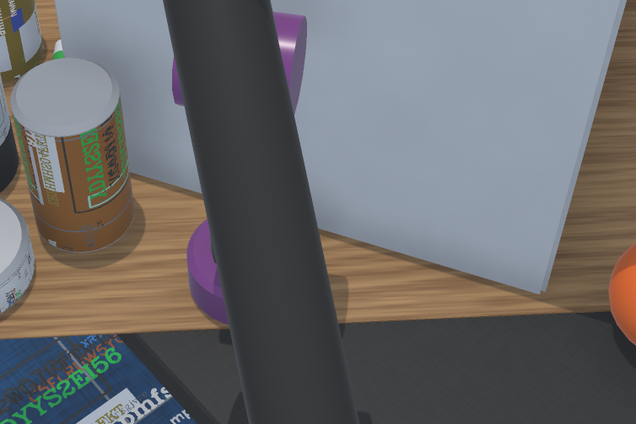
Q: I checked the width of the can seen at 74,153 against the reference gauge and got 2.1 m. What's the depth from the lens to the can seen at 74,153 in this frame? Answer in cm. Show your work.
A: 2.1 m can't be right, so I'll go by the picture.
Real span ≈ 6.4 cm
Edges: (22, 163), (126, 146)
Apparent span = √((126 - 22)² + (163 - 146)²) = 105 px
Focal length ≈ 1240 px
Distance = focal length · real span / apparent span = 1240 · 6.4 / 105 = 75.6 cm
